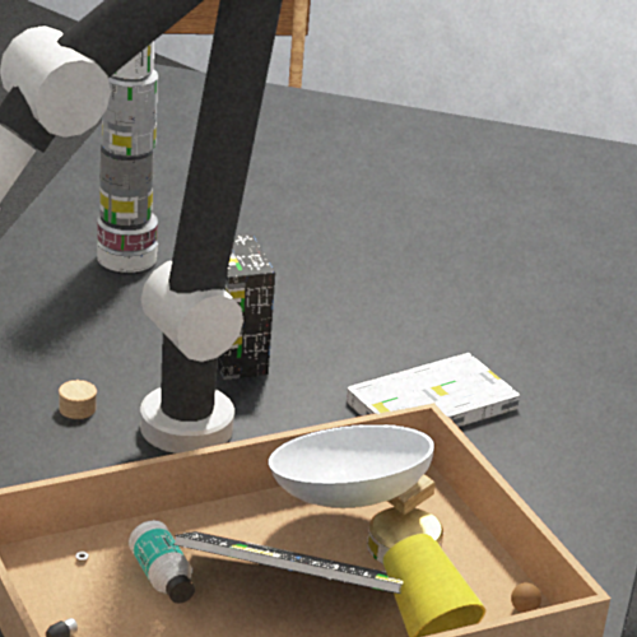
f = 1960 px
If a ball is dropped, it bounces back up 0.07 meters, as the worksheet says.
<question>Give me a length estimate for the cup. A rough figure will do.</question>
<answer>0.1 meters</answer>
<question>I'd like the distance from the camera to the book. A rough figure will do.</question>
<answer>2.1 meters</answer>
